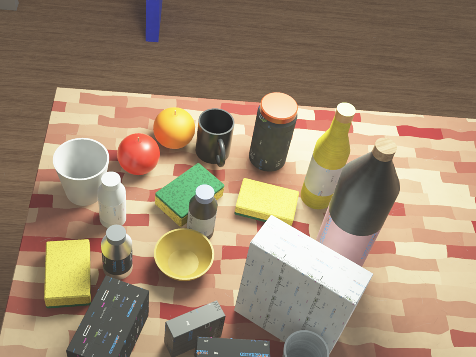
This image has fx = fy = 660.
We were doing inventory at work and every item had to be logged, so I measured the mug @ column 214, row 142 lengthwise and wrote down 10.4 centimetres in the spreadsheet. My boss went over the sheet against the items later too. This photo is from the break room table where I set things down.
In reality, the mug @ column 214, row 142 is 6.5 centimetres wide.
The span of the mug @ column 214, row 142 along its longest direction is 10.4 centimetres.
